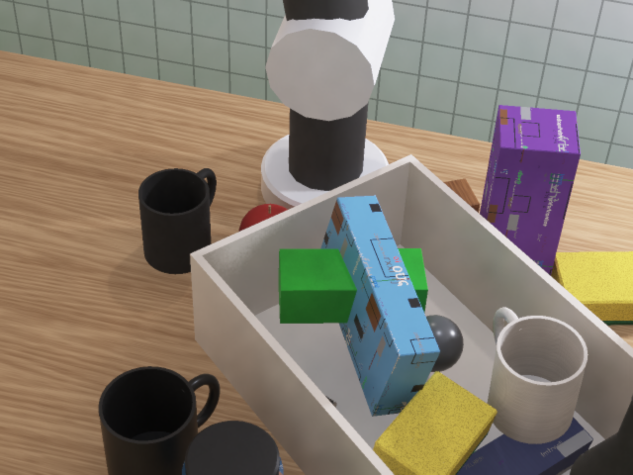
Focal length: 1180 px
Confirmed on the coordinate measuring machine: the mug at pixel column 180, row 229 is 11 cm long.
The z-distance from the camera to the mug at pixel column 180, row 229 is 120 cm.
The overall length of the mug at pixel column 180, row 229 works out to 11 cm.
